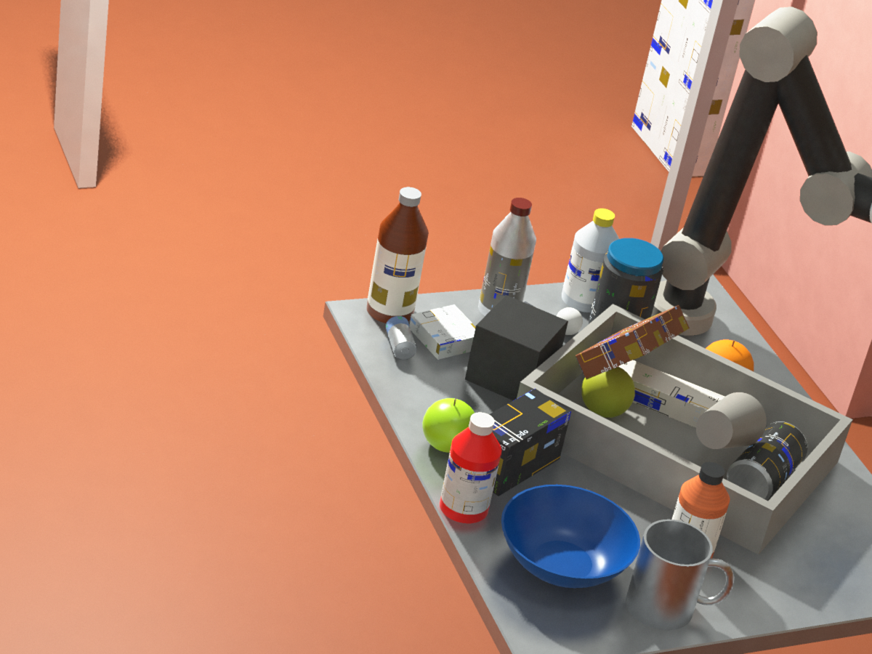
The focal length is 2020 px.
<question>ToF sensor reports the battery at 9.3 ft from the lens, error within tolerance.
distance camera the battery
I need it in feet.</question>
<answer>9.3 ft</answer>
